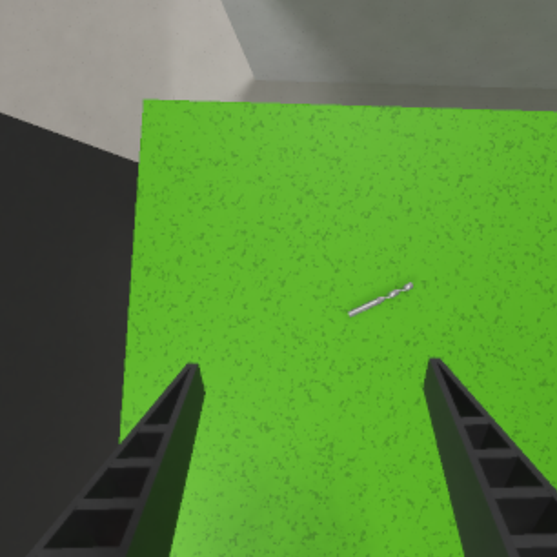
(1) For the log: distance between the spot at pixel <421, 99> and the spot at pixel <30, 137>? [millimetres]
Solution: About 946 millimetres.
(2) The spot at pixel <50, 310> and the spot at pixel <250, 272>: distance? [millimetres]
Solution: About 451 millimetres.
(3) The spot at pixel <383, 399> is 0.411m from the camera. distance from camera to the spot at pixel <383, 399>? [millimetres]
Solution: 411 millimetres.
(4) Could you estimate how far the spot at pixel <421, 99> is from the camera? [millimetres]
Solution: About 981 millimetres.
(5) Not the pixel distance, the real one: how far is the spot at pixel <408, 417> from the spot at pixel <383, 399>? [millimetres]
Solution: About 32 millimetres.
